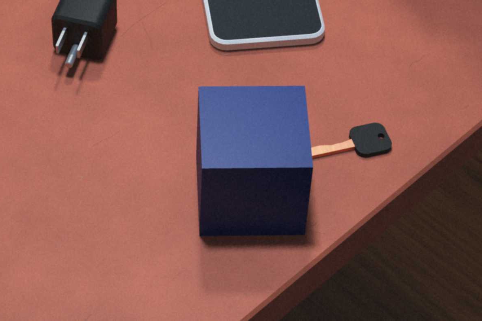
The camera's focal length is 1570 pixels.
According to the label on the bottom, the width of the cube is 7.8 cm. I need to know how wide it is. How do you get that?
Real size = 7.8 cm (as stated)
Answer: 7.8 cm
